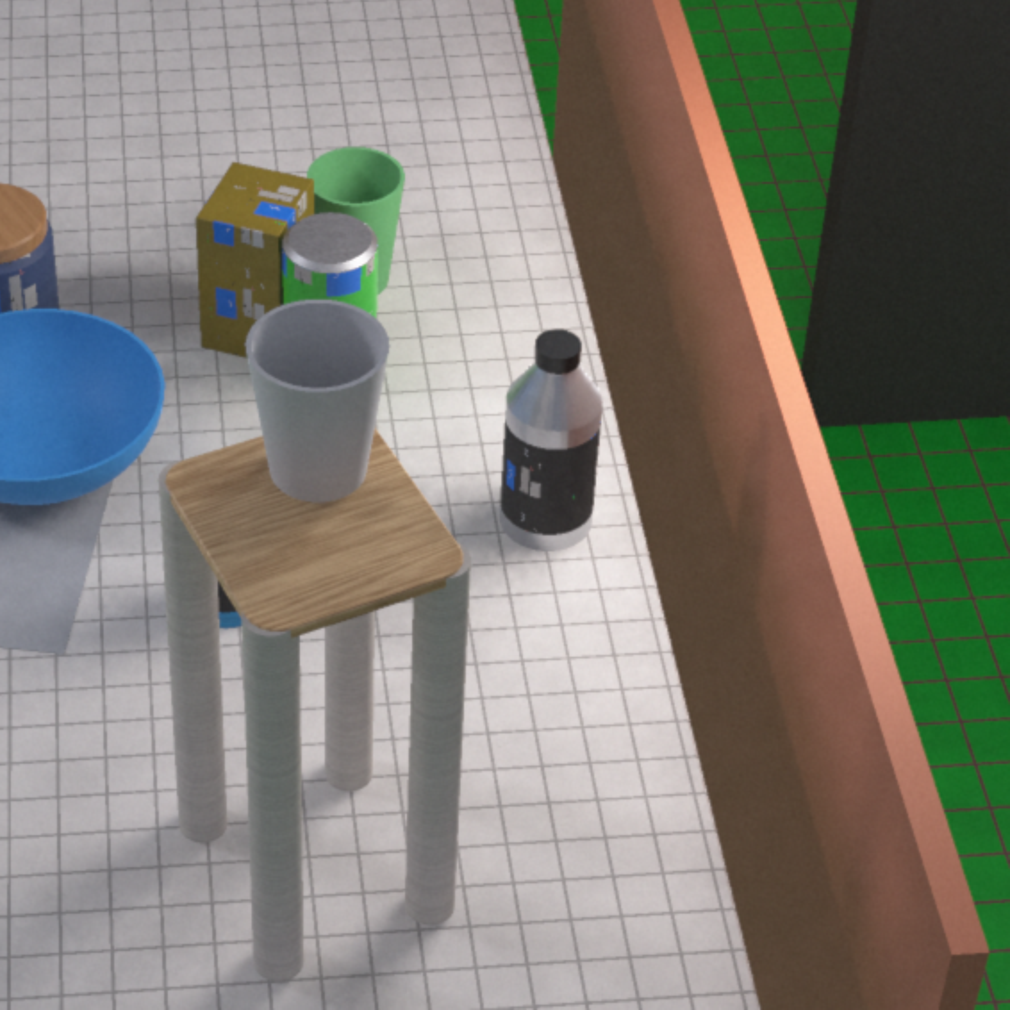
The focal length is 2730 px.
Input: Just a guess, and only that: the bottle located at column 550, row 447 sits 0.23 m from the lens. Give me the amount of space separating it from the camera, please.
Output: around 1.77 m
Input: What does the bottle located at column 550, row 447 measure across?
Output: around 0.06 m
